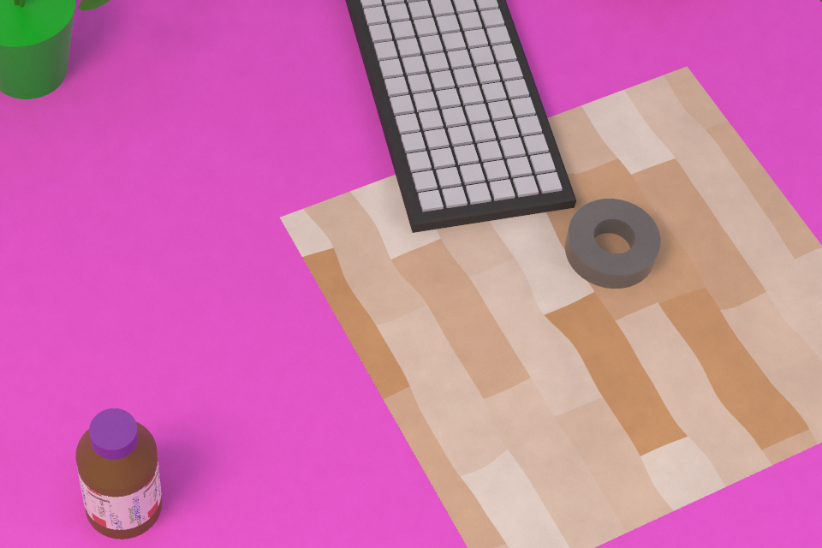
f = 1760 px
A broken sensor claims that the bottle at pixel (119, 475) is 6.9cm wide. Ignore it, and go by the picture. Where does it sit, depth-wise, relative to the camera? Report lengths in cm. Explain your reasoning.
Real size ≈ 5.1 cm
Edge pixels: (80, 478), (159, 468)
Size in the image = √((159 - 80)² + (478 - 468)²) = 80 px
Depth = focal length · real size / size in the image = 1760 · 5.1 / 80 = 112.2 cm
